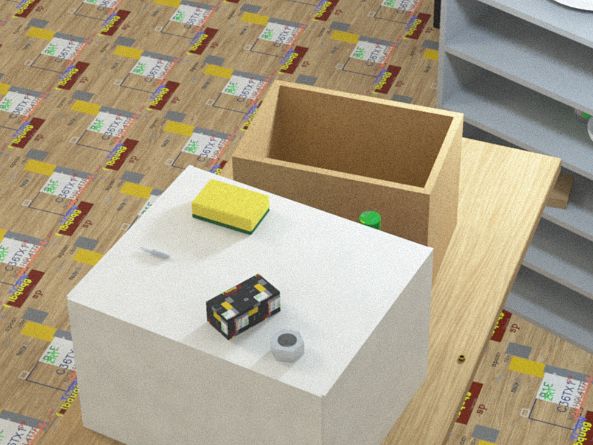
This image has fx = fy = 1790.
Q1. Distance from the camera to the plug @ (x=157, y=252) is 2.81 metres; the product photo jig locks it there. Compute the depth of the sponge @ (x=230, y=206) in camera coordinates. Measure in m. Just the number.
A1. 2.86

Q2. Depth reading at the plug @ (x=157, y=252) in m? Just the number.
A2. 2.81

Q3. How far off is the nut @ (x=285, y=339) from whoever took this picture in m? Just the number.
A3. 2.65

